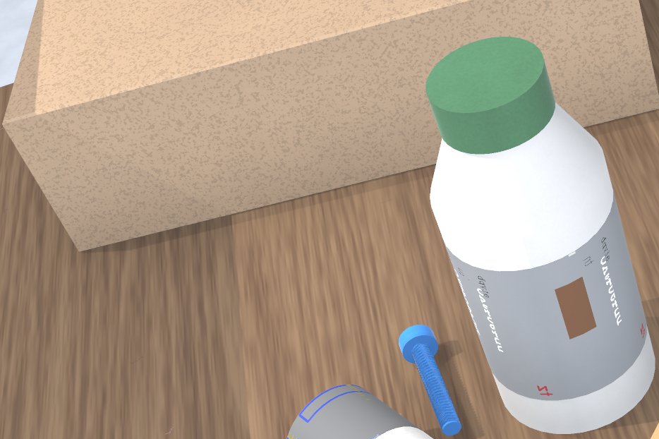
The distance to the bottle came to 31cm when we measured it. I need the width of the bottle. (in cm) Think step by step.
Distance from the camera ≈ 31.0 cm (your figure)
Edge pixels: (452, 264), (616, 206)
Size in pixels = sqrt((616 - 452)^2 + (264 - 206)^2) = 174 px
Focal length ≈ 1460 px
True size = distance from the camera * size in pixels / focal length = 31.0 * 174 / 1460 = 3.7 cm
